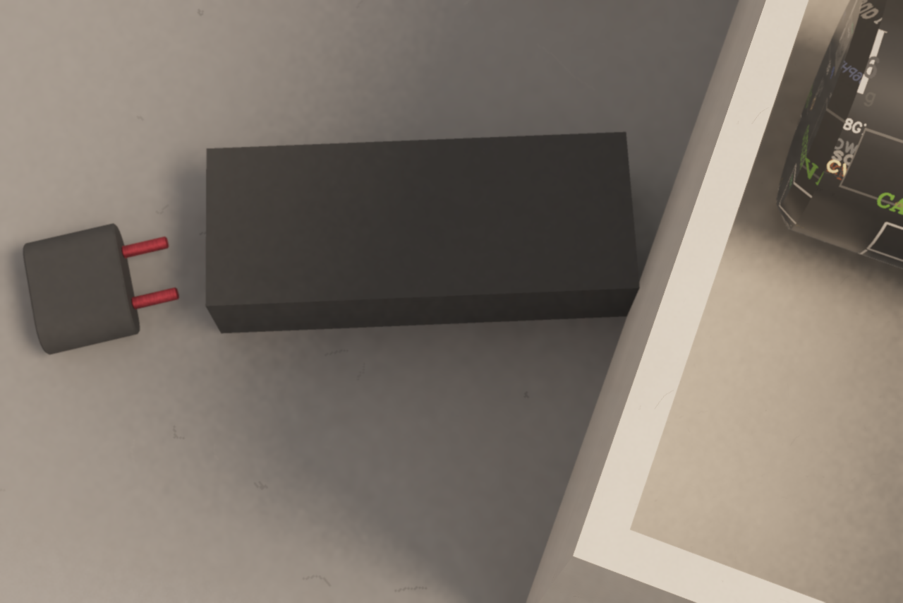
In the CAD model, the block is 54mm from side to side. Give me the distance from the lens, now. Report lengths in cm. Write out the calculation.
Physical span = 5.4 cm (as stated)
Edges: (416, 140), (423, 324)
Span in the image = sqrt((423 - 416)^2 + (324 - 140)^2) = 184 px
Focal length: about 1420 px
Depth = focal length * physical span / span in the image = 1420 * 5.4 / 184 = 41.7 cm
